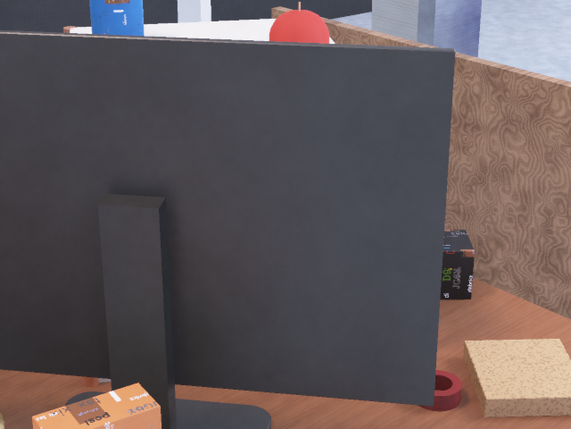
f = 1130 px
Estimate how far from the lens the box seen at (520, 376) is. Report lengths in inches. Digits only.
47.8
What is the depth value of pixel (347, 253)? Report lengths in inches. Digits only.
39.5
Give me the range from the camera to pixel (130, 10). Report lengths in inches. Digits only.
51.7
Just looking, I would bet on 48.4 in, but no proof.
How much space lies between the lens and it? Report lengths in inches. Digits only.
51.7
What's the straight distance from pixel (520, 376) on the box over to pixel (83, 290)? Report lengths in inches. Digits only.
18.8
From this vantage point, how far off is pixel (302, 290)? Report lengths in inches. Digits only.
40.3
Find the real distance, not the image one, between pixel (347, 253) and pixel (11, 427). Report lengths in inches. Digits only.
16.5
